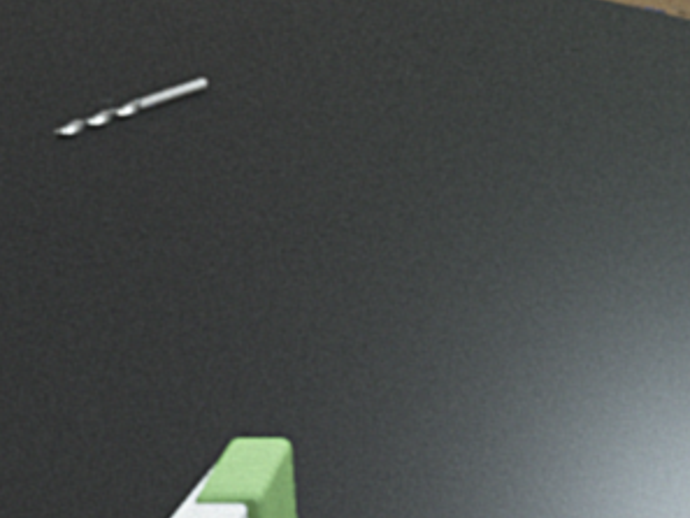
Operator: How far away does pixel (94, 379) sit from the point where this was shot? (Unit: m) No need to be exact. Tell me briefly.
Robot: Seen from the camera, pixel (94, 379) lies at a depth of 0.27 m.
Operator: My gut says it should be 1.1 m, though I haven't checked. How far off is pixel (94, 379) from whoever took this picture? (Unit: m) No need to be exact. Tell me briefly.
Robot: Pixel (94, 379) sits 0.27 m from the camera.
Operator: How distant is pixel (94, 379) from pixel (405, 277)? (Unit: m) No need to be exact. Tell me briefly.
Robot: The straight-line distance between pixel (405, 277) and pixel (94, 379) is 0.09 m.
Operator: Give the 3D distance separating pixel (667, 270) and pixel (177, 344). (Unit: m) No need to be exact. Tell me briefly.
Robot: Taking depth into account, pixel (667, 270) and pixel (177, 344) are 0.14 m apart.
